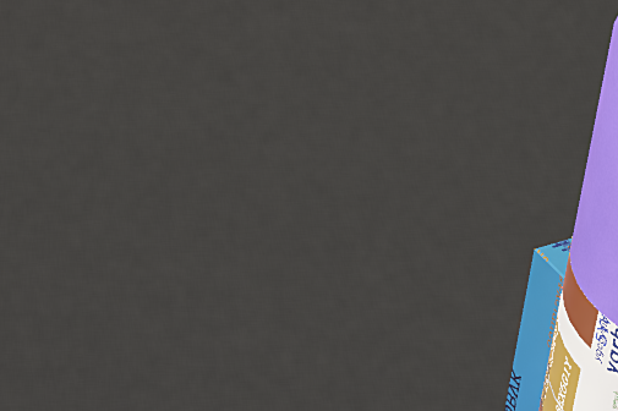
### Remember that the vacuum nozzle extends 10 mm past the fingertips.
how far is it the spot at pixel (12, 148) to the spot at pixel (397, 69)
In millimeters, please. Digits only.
412

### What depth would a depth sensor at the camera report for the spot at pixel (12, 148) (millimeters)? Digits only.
2493

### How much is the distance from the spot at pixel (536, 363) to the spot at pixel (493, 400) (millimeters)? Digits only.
1149

